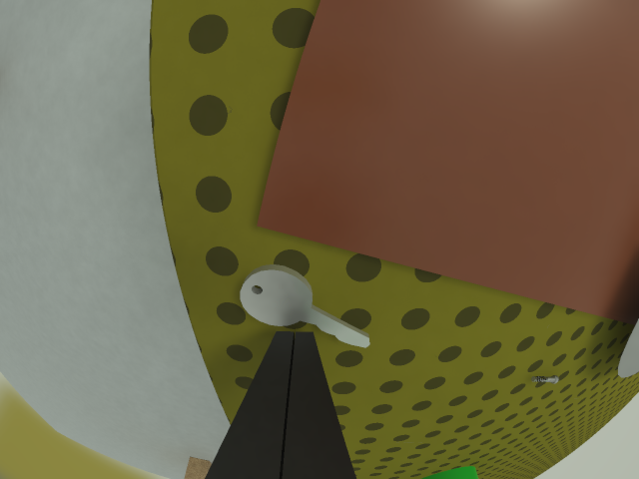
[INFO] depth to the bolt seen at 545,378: 13.9cm.
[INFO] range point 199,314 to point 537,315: 16.1cm.
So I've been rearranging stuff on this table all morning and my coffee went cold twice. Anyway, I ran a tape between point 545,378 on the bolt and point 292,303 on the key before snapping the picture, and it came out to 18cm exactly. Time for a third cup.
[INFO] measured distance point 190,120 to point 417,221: 7.6cm.
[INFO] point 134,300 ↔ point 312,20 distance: 127.7cm.
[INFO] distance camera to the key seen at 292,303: 10.1cm.
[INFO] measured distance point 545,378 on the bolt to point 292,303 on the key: 18cm.
